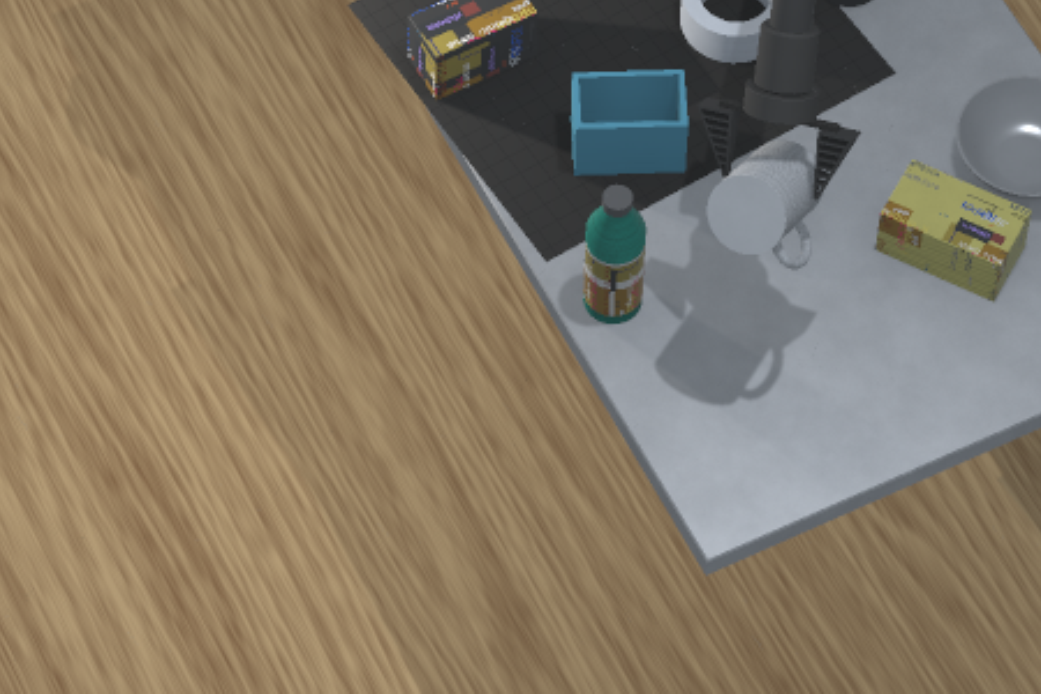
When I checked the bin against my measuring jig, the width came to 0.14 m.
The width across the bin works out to 0.14 m.
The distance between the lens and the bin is 6.34 m.
